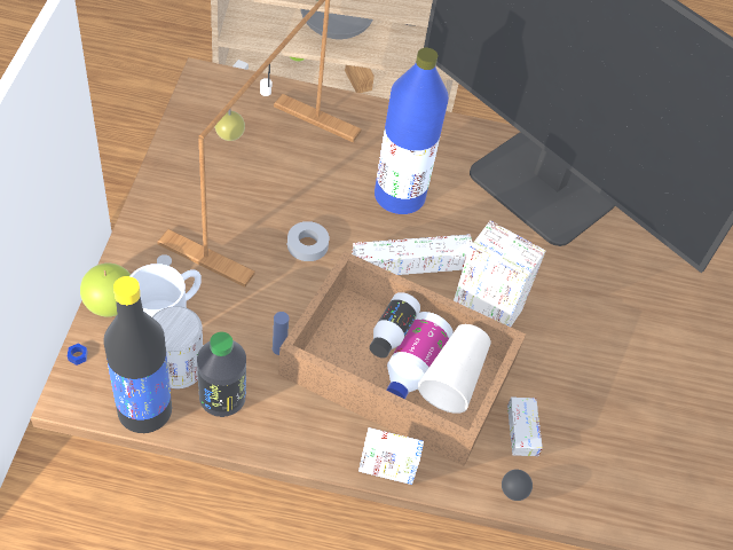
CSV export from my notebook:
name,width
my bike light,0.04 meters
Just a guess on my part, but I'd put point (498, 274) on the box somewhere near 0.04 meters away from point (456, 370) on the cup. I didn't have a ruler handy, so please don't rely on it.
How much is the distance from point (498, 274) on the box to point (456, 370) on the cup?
0.16 meters

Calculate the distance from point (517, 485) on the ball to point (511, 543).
0.68 meters

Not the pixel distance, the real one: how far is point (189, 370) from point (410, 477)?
0.34 meters

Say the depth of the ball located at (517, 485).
1.4 meters

